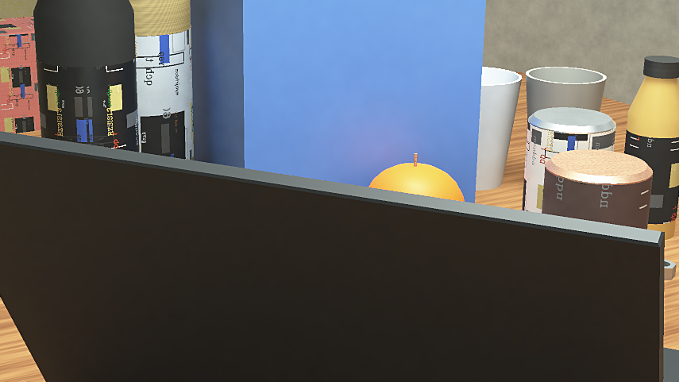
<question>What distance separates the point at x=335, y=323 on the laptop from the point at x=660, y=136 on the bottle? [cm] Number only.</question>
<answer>53.2</answer>
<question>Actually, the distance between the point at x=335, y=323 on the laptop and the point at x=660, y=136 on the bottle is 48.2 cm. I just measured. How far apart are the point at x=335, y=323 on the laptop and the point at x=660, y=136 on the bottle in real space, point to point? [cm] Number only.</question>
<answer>48.2</answer>
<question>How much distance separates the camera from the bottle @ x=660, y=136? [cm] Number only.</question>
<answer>90.4</answer>
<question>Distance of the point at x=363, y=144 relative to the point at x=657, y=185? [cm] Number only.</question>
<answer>22.4</answer>
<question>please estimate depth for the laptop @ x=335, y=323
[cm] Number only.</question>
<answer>49.6</answer>
